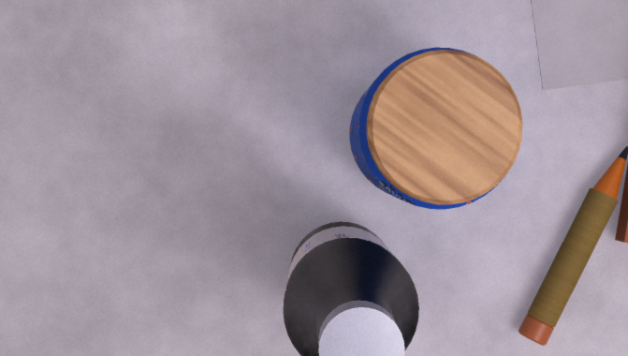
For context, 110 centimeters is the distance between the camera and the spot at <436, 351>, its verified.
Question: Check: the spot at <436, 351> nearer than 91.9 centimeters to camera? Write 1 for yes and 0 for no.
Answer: 0

